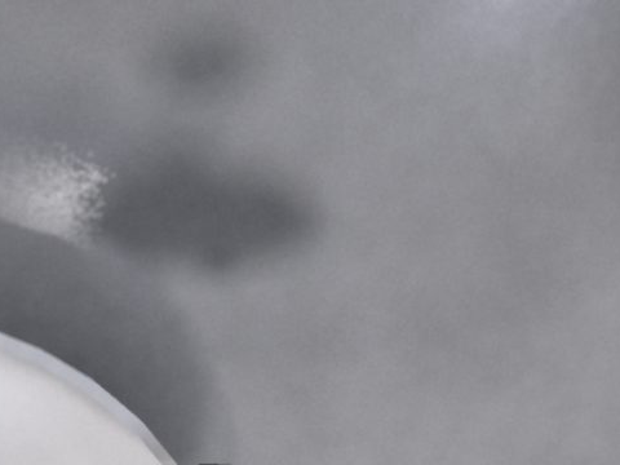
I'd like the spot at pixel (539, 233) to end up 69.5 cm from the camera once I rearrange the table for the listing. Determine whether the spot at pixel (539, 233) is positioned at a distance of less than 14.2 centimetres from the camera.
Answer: no
